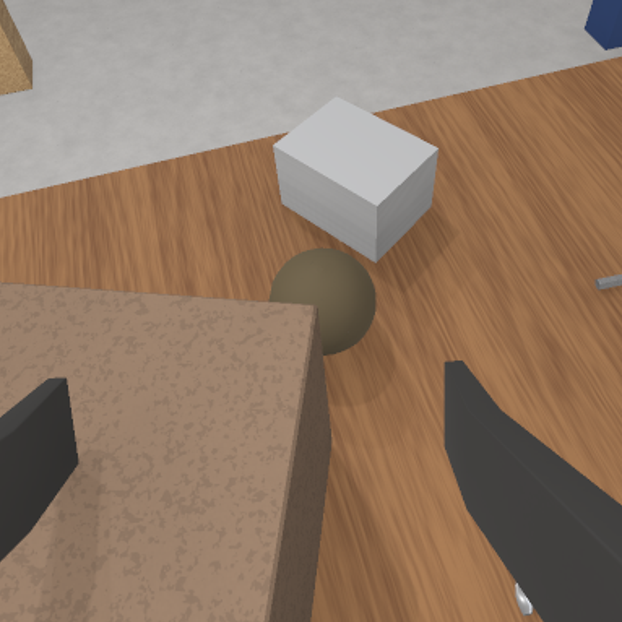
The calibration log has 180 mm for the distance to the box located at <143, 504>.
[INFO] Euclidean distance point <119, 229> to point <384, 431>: 214 mm
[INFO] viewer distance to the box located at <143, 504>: 180 mm
